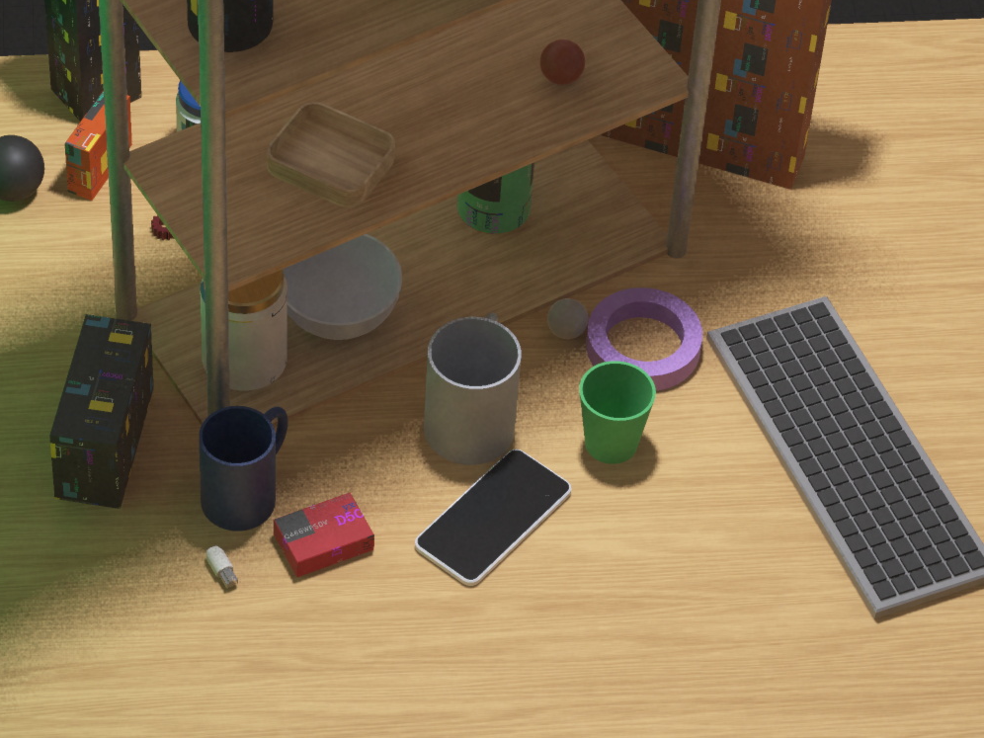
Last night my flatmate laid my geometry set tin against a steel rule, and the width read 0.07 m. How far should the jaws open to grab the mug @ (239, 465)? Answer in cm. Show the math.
Depth ≈ 315.3 cm
Edge pixels: (200, 468), (275, 468)
Size in pixels = 275 - 200 = 75 px
Focal length ≈ 3440 px
True size = depth × size in pixels / focal length = 315.3 × 75 / 3440 = 6.9 cm
